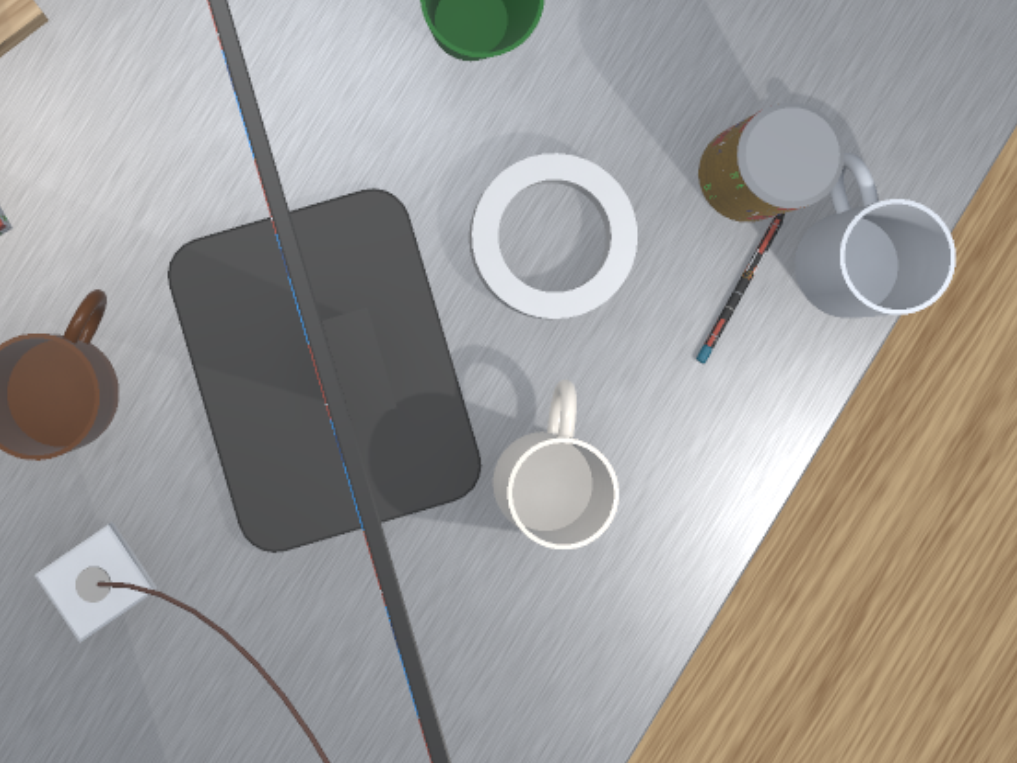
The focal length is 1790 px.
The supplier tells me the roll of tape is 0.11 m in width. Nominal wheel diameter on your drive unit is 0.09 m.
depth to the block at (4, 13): 1.17 m.
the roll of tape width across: 0.11 m.
